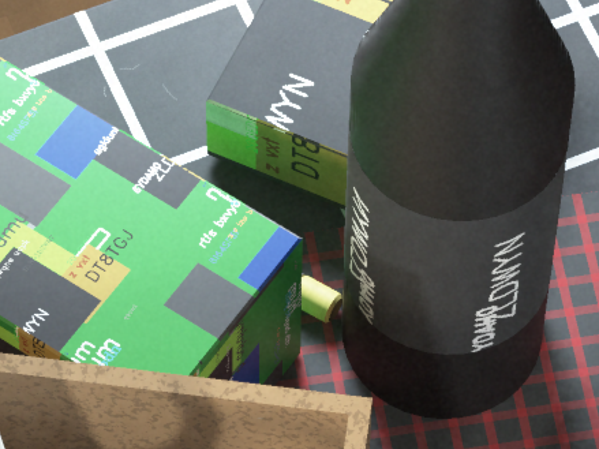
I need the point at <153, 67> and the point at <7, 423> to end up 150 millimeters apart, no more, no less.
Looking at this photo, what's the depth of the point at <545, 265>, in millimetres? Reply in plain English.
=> It's roughly 1066 millimeters from the lens.
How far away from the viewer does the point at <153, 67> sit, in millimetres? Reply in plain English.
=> Estimated at 1179 millimeters.
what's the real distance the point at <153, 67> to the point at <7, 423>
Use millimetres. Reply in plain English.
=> It comes to 200 millimeters.
